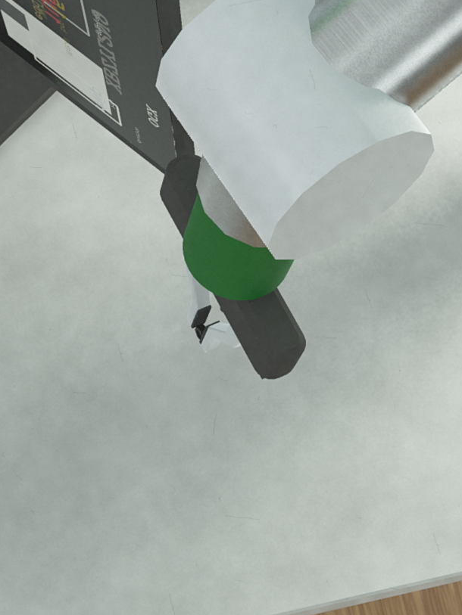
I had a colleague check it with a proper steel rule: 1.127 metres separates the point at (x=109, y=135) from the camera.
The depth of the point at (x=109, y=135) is 1.127 metres.
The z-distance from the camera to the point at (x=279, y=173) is 0.634 metres.
